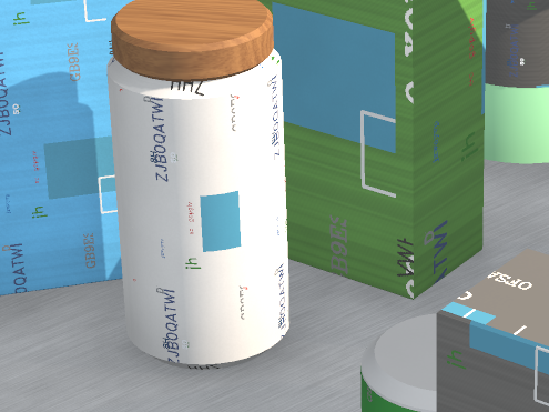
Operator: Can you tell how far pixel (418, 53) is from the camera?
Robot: The camera is 87 cm from pixel (418, 53).
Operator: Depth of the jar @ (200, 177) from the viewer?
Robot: I'd say 82.8 cm.
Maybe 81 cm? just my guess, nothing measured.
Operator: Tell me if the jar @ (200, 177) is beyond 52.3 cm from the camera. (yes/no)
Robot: yes
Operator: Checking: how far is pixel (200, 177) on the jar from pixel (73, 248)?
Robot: It comes to 12.3 cm.
